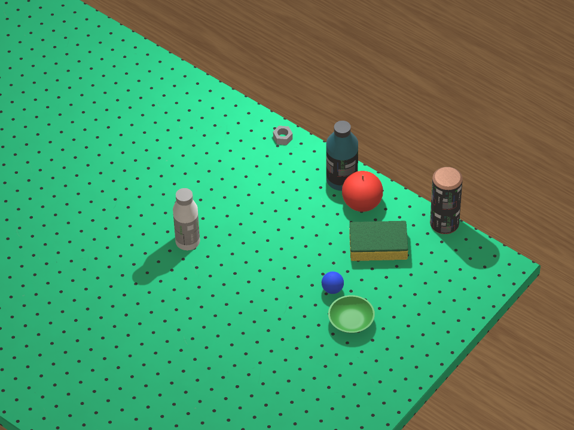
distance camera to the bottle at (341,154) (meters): 3.99
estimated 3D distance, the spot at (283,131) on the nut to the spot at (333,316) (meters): 0.44
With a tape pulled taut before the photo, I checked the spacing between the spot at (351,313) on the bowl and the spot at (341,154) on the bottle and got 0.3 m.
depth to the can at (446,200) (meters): 3.91
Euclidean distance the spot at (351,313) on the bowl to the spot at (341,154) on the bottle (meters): 0.3
